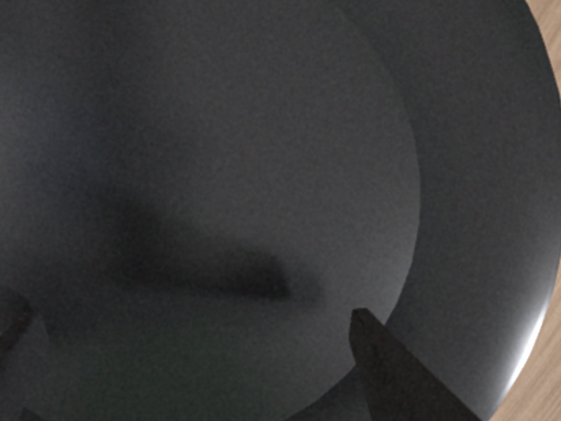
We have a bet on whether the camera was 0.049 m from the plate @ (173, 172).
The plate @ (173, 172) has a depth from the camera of 0.098 m.
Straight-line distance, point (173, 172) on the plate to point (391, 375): 0.062 m.
